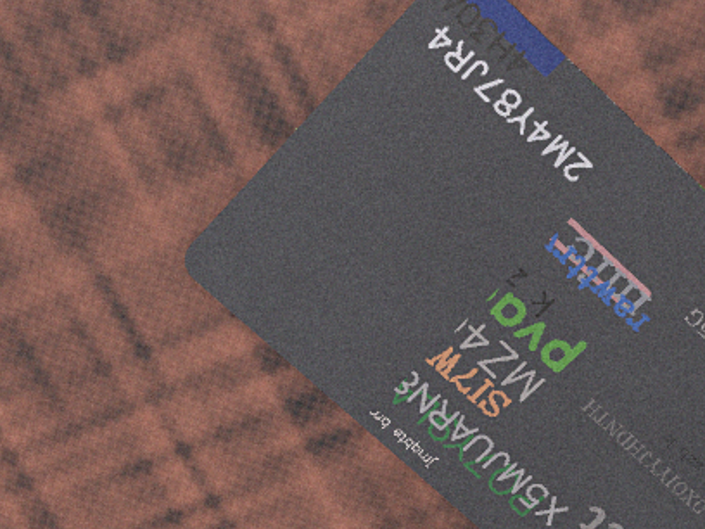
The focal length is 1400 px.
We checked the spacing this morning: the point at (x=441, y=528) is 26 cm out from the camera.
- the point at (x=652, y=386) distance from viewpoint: 24.1 cm.
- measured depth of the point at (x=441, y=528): 26 cm.
